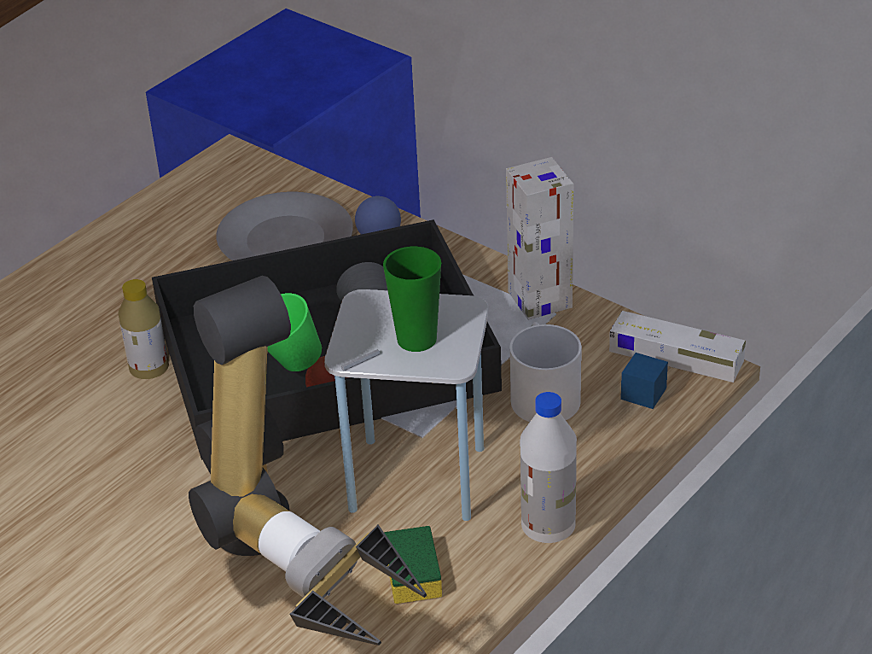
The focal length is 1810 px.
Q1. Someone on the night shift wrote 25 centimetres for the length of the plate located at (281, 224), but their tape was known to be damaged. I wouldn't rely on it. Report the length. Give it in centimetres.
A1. 19 centimetres

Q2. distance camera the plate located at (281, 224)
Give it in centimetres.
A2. 267 centimetres

